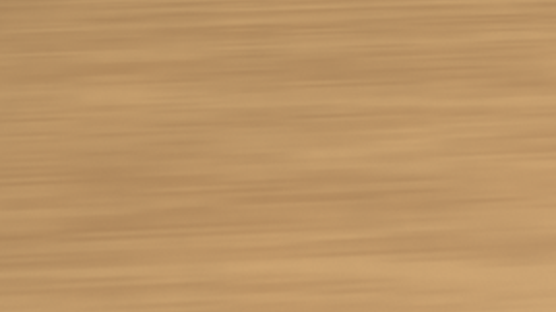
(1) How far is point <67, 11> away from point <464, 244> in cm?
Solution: Roughly 20.3cm in a straight line.
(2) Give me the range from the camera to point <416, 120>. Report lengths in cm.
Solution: Around 27.3cm.
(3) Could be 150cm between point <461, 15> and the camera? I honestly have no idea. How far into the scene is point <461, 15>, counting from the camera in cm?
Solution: About 30.9cm from the camera.
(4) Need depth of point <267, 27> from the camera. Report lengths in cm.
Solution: Maybe 29.8cm.
